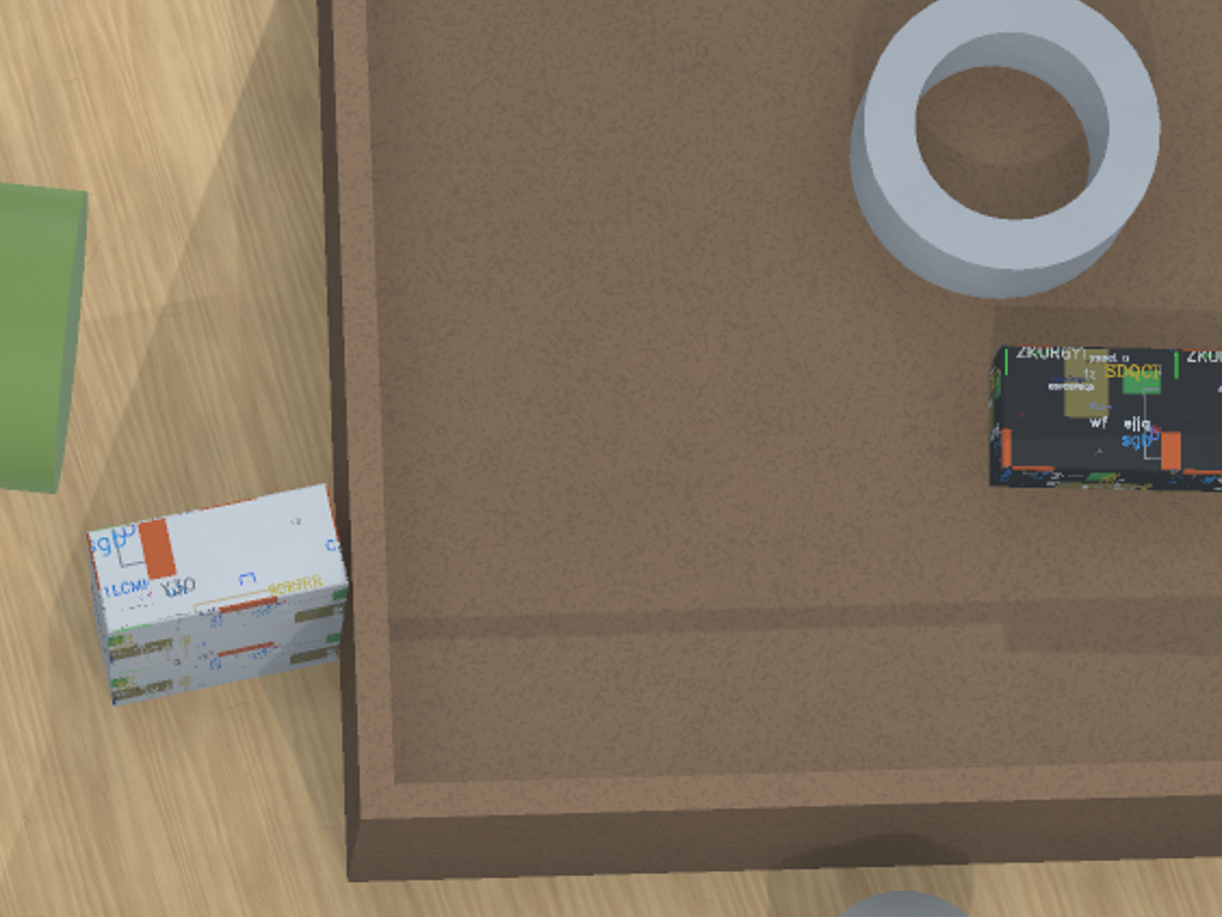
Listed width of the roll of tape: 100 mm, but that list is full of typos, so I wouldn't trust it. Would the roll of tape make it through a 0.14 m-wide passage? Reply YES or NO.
YES.
